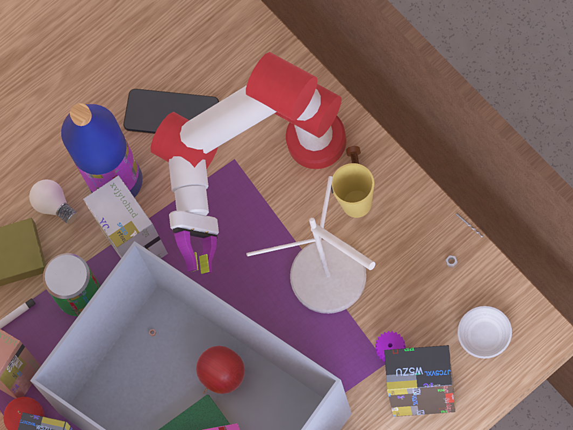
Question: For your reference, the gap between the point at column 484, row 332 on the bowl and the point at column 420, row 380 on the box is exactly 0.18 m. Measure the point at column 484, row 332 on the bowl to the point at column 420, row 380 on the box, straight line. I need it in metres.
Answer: 0.18 m

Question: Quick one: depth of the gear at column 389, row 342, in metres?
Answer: 2.71 m

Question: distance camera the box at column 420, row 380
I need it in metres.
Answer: 2.57 m

